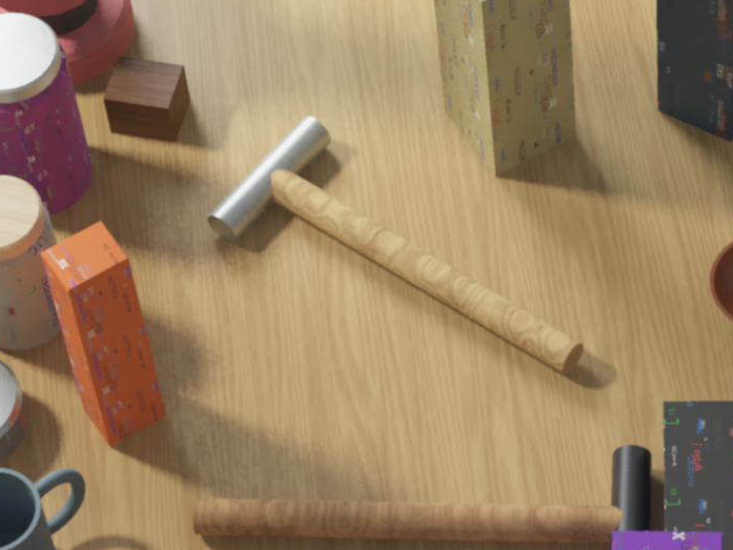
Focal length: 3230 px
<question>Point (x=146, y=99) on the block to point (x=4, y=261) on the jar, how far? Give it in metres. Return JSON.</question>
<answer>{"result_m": 0.22}</answer>
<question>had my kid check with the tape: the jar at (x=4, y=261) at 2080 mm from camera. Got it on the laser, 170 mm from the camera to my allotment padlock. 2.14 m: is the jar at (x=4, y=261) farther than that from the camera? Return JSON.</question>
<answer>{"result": false}</answer>
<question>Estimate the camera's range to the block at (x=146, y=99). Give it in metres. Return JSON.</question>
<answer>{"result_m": 2.23}</answer>
